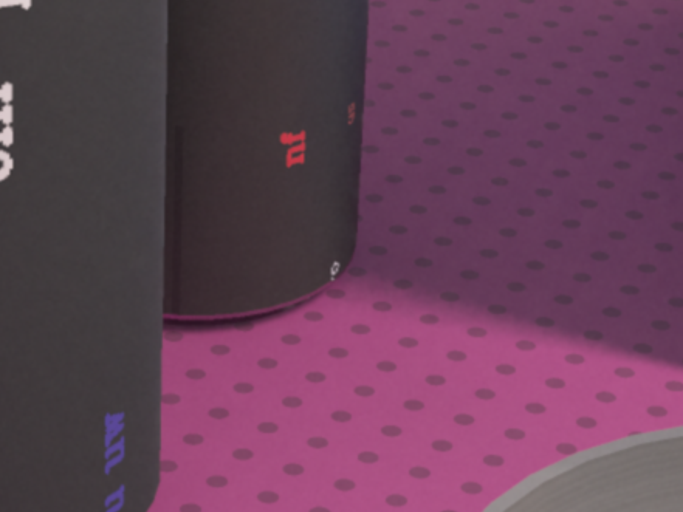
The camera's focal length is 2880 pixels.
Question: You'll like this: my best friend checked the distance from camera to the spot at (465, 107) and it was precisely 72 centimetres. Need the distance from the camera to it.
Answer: The answer is 72 centimetres.

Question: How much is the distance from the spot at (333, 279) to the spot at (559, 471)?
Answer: It comes to 13.3 centimetres.

